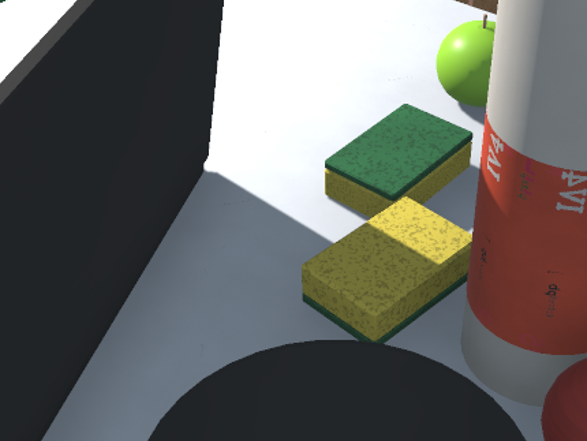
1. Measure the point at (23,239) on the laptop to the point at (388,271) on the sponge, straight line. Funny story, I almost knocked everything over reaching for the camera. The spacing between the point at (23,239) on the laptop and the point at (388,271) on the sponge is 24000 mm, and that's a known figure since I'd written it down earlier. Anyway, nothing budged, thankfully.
I think there's been a mix-up: it looks like 231 mm, not 24000 mm.
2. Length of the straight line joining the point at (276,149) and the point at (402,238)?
154 mm
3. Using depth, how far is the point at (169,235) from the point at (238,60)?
211 mm
